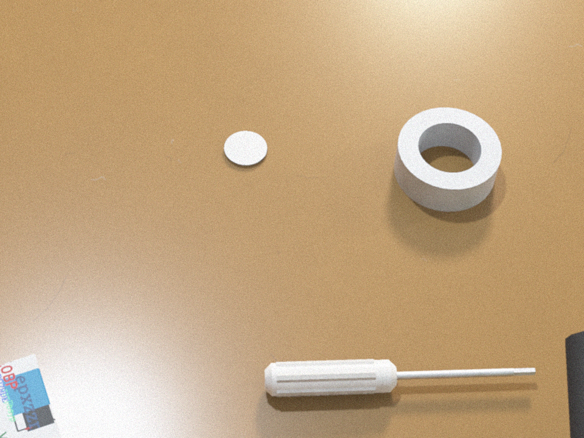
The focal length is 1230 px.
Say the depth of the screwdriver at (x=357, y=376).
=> 0.544 m
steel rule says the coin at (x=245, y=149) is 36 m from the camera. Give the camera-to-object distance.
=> I think there's been a mix-up: it looks like 0.631 m, not 36 m.
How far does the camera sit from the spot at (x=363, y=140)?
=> 0.64 m
